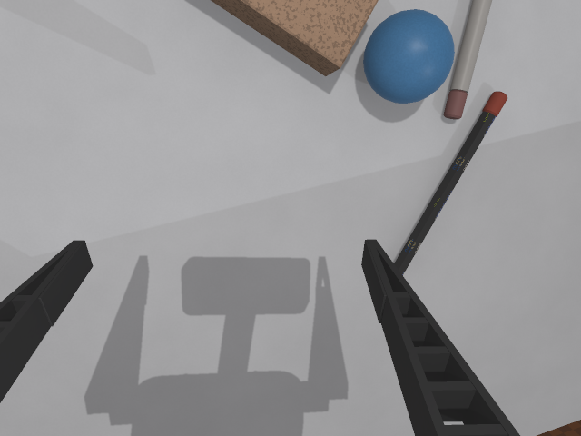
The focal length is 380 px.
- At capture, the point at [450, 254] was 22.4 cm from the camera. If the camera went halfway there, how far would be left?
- 11.2 cm
